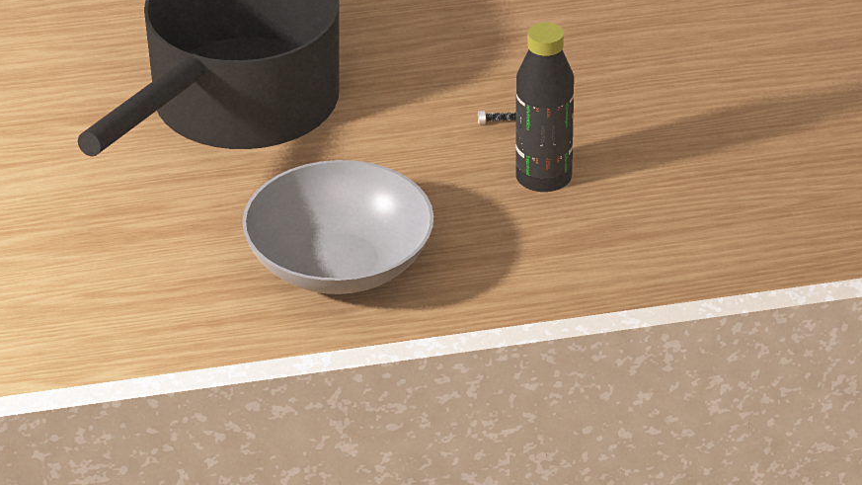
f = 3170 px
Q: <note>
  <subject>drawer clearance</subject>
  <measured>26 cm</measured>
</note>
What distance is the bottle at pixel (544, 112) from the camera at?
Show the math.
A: Real span ≈ 4.7 cm
Endpoints: (517, 106), (573, 107)
Span in the image = √((573 - 517)² + (107 - 106)²) = 56 px
Distance = focal length × real span / span in the image = 3170 × 4.7 / 56 = 266.1 cm
